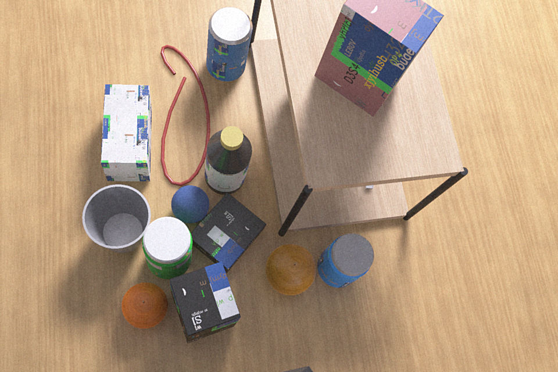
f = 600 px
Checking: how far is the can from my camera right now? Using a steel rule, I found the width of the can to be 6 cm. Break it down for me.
True size: about 6.0 cm, as given
Endpoints: (207, 43), (249, 45)
Apparent size = sqrt((249 - 207)^2 + (45 - 43)^2) = 42 px
Distance = focal length * true size / apparent size = 600 * 6.0 / 42 = 85.7 cm
